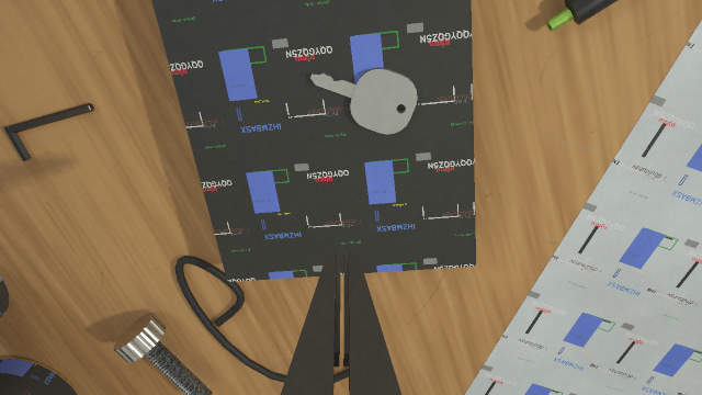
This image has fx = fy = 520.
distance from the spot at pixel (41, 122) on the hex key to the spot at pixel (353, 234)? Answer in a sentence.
Going straight from the spot at pixel (41, 122) on the hex key to the spot at pixel (353, 234) covers 168 mm.

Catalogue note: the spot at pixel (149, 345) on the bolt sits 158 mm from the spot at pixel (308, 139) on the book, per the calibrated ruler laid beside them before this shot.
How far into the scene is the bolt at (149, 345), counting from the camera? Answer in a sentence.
Measured from the camera, the bolt at (149, 345) is 295 mm away.

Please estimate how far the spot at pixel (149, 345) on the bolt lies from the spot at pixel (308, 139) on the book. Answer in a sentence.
The direct distance between the spot at pixel (149, 345) on the bolt and the spot at pixel (308, 139) on the book works out to 158 mm.

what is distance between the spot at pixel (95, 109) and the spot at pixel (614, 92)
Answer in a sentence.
The segment joining the spot at pixel (95, 109) and the spot at pixel (614, 92) has a length of 251 mm.

